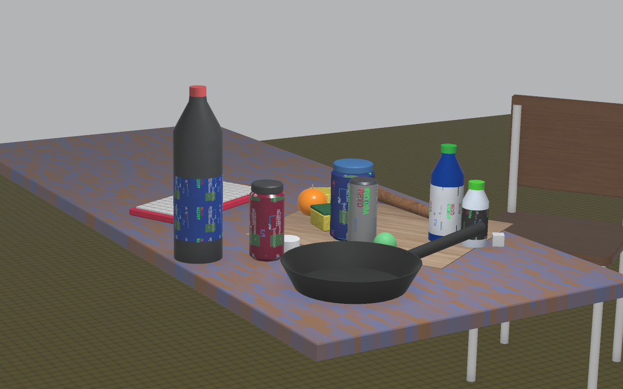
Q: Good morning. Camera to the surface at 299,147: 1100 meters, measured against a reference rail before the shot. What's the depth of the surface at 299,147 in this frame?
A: I think there's been a mix-up: it looks like 7.6 meters, not 1100 meters.
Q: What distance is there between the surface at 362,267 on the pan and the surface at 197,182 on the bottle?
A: 0.33 meters
